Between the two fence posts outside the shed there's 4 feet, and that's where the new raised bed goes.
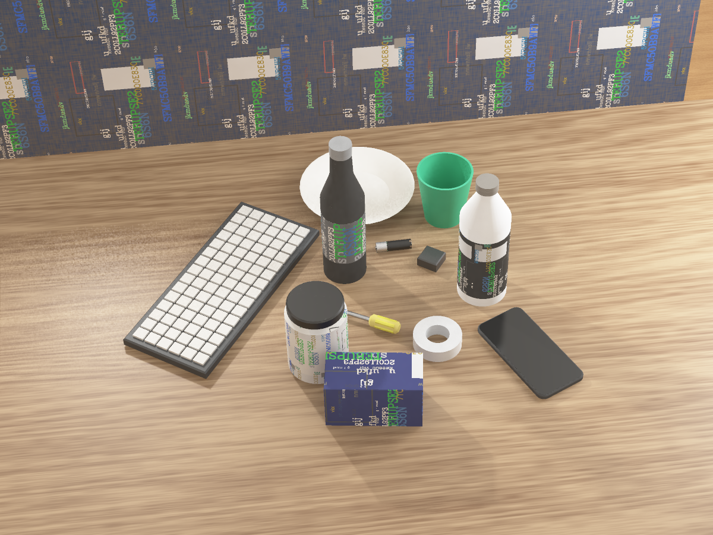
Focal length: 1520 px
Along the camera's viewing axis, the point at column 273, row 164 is 7.5 feet out.
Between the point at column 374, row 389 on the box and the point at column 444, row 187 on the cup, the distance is 1.4 feet.
